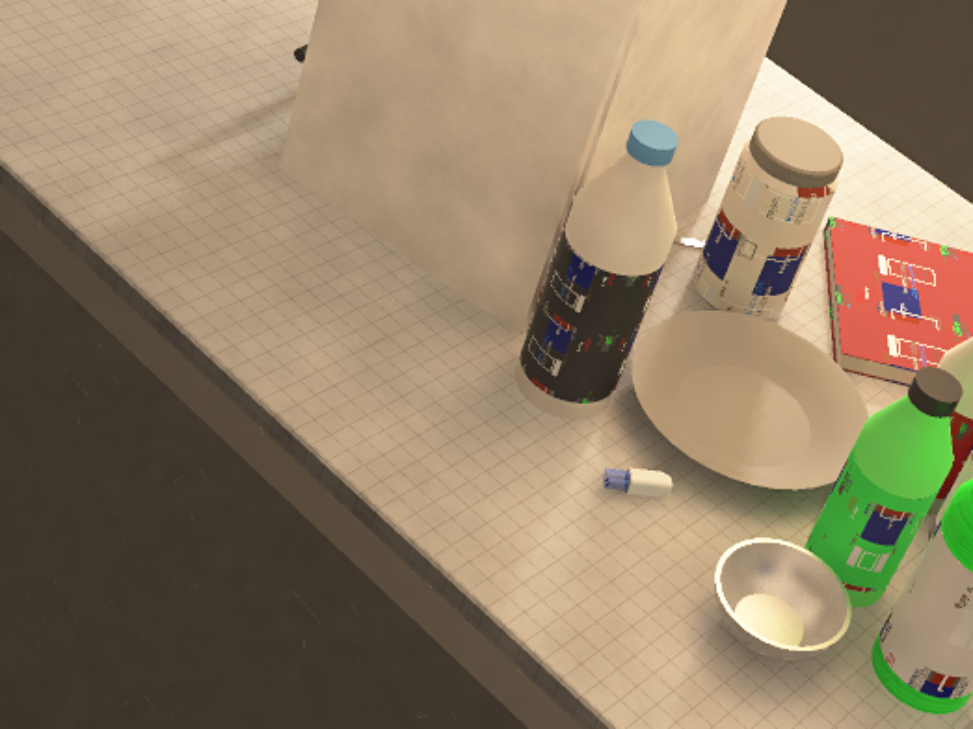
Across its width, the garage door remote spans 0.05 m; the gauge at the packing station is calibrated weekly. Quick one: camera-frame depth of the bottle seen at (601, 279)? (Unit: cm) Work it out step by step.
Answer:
True span ≈ 6.4 cm
Opposite edges: (557, 250), (653, 286)
Span in pixels = sqrt((653 - 557)^2 + (286 - 250)^2) = 103 px
Focal length ≈ 1970 px
Distance = focal length * true span / span in pixels = 1970 * 6.4 / 103 = 122.4 cm
